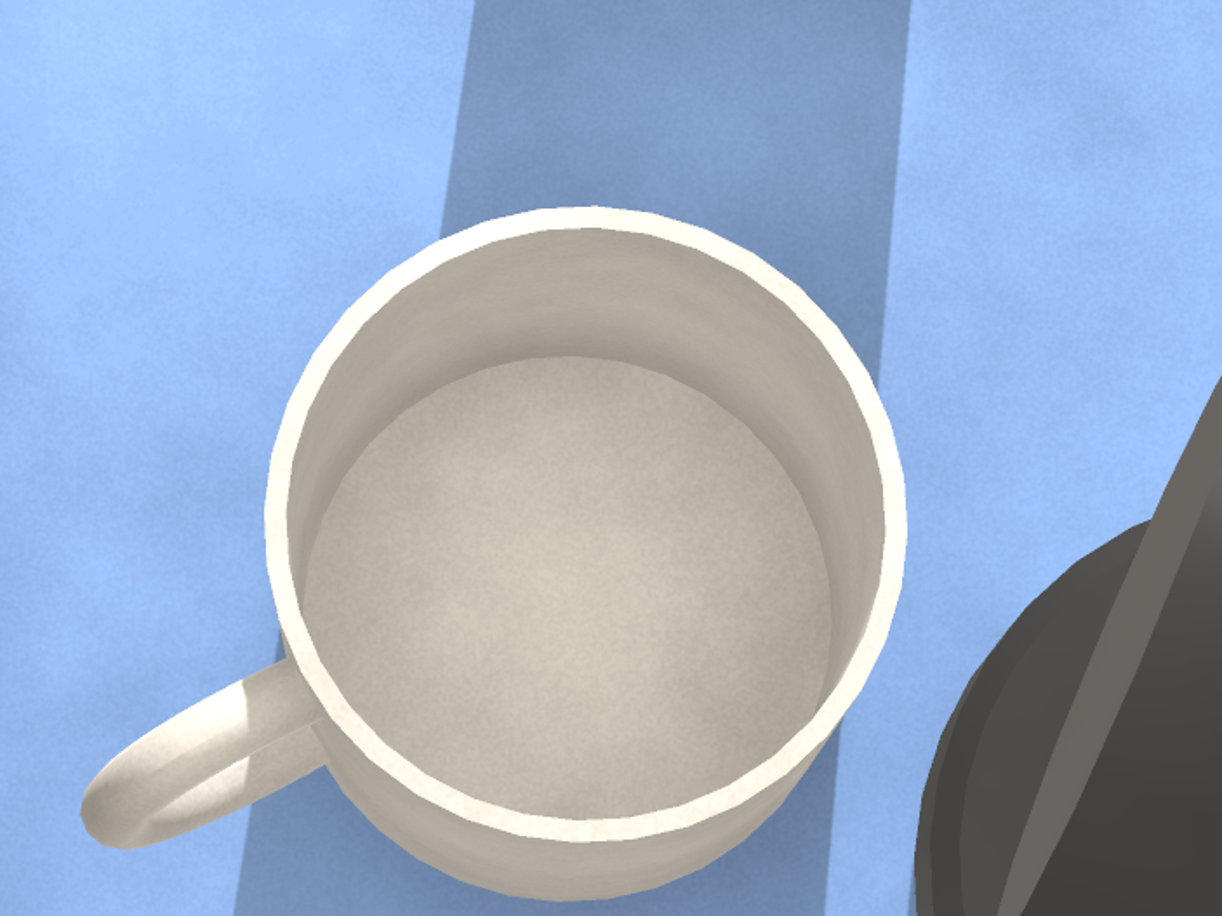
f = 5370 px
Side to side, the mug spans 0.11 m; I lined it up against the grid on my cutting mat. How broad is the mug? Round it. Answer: 0.11 m
